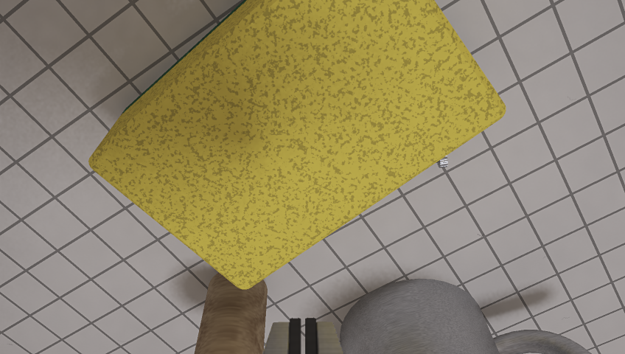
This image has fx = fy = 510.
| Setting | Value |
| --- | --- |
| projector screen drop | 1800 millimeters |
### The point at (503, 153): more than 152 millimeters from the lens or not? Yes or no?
Yes.

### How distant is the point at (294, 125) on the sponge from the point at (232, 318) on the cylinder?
92 millimeters.

